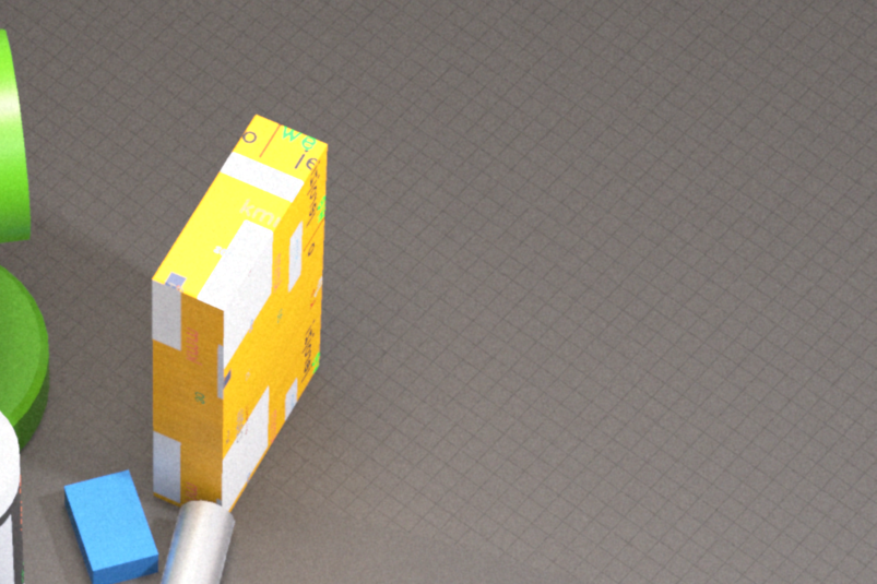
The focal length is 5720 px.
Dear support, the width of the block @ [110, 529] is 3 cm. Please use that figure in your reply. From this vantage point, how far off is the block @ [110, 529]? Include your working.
True size = 3.0 cm (as stated)
Edge pixels: (77, 540), (144, 518)
Size in the image = √((144 - 77)² + (540 - 518)²) = 71 px
Distance = focal length · true size / size in the image = 5720 · 3.0 / 71 = 241.7 cm
